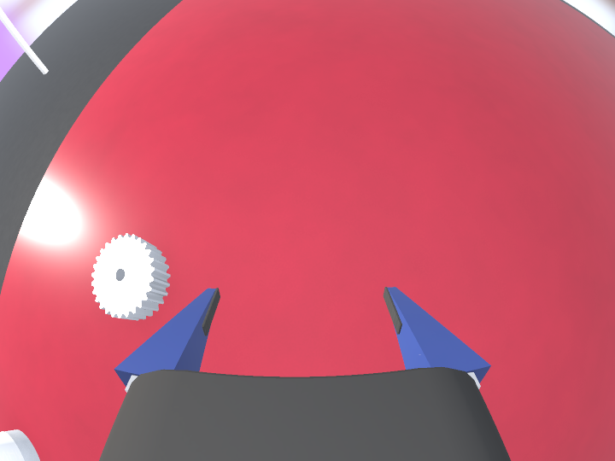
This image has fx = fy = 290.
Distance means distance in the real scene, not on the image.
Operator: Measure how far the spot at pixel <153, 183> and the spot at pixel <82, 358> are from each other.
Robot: around 5 inches
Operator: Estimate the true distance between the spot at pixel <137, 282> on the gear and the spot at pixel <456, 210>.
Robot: around 7 inches
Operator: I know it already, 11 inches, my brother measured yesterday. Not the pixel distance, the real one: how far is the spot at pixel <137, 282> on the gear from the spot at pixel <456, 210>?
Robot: 11 inches
